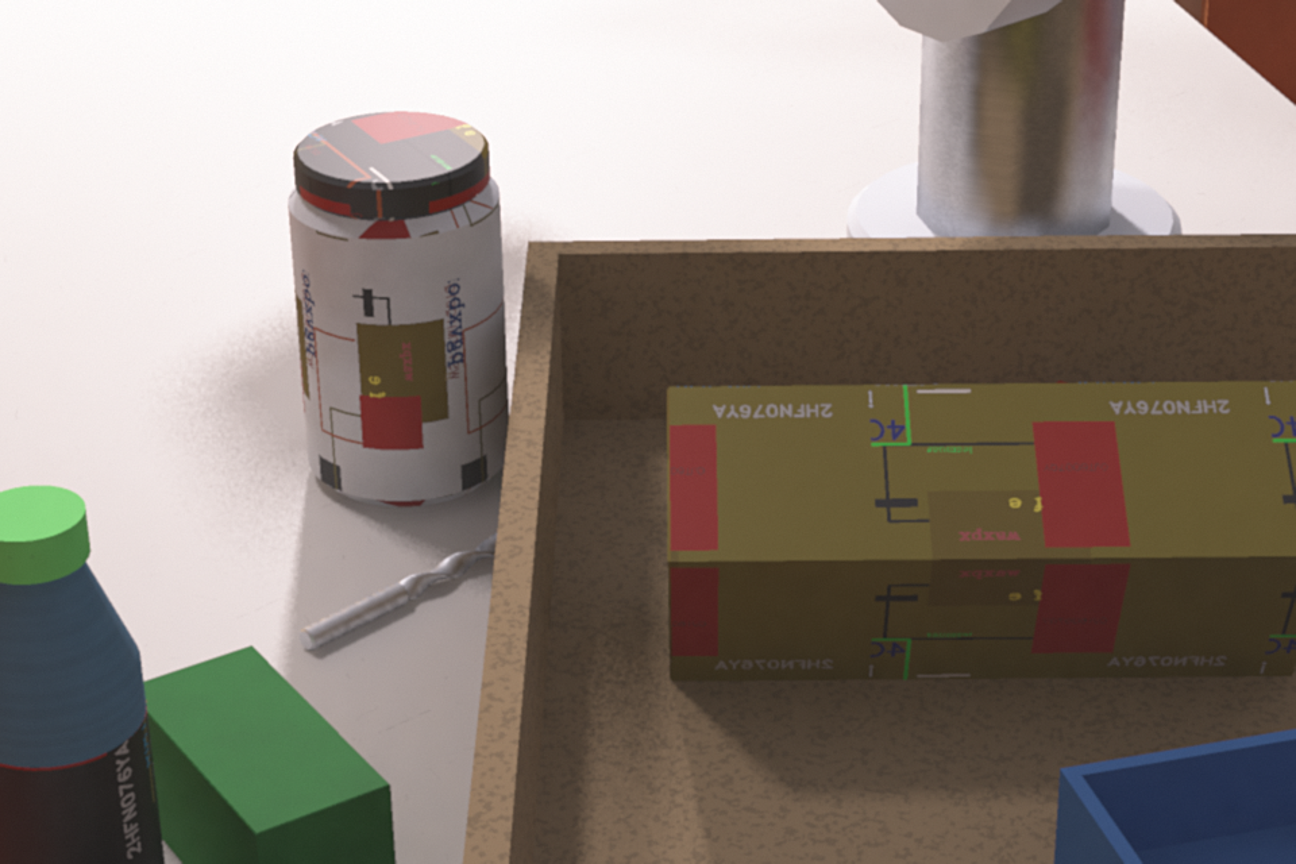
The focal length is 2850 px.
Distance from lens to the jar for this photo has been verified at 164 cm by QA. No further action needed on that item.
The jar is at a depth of 164 cm.
